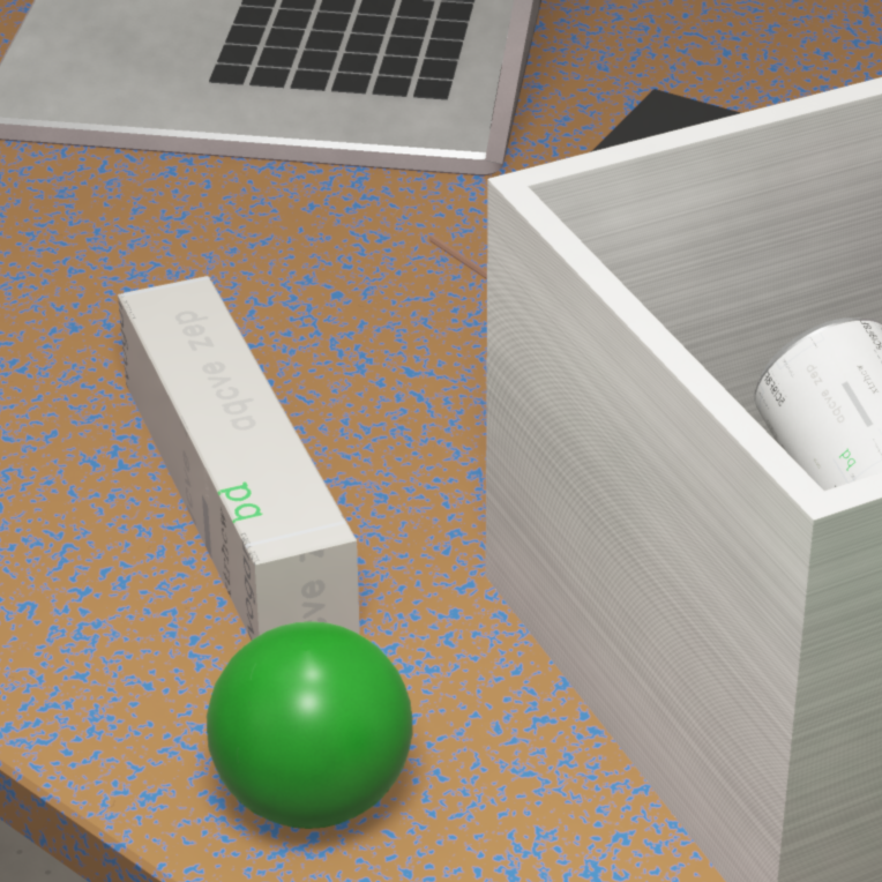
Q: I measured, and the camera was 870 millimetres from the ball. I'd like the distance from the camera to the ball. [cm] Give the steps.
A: Depth: about 87.0 cm (given)
So the depth is 87.0 cm.
